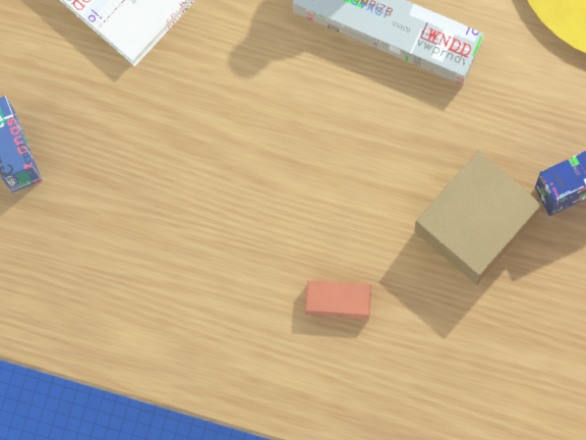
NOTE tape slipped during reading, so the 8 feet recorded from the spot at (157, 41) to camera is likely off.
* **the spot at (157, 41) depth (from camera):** 9 feet
